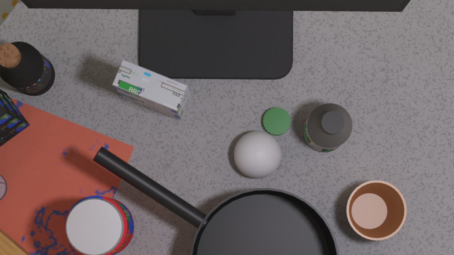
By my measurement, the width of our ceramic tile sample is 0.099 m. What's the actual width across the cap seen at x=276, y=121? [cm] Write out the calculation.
Distance from the camera ≈ 191.7 cm
Endpoints: (263, 121), (290, 121)
Size in pixels = 290 − 263 = 27 px
Focal length ≈ 1360 px
Actual size = distance from the camera × size in pixels / focal length = 191.7 × 27 / 1360 = 3.8 cm
